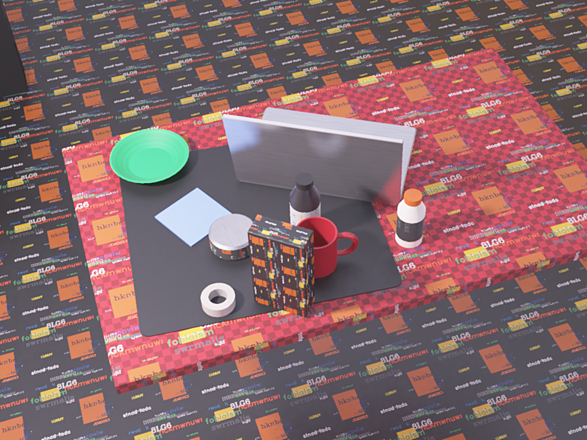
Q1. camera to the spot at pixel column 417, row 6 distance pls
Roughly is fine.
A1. 3.3 m

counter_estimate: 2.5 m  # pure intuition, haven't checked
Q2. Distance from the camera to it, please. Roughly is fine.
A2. 3.3 m

